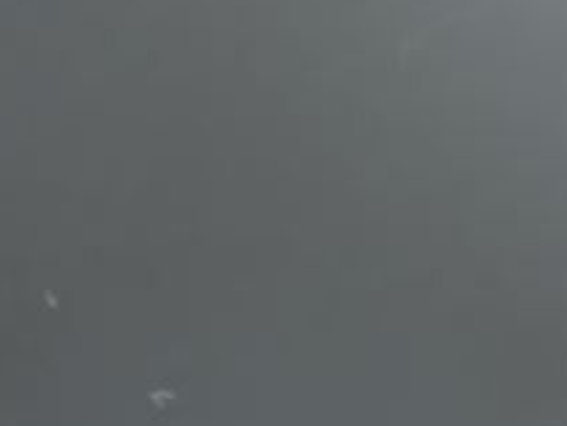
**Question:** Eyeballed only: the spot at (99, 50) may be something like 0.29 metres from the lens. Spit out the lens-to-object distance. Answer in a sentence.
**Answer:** It's 0.131 metres away.

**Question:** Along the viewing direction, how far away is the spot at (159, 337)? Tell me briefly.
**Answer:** Around 0.145 metres.

